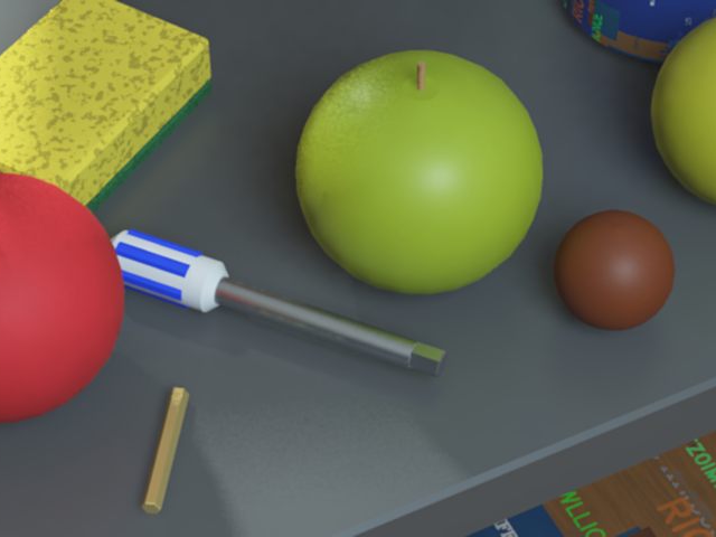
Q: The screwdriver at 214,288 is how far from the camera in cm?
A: 65.4
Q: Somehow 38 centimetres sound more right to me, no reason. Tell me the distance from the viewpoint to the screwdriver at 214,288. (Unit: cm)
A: 65.4
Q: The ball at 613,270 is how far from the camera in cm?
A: 63.1
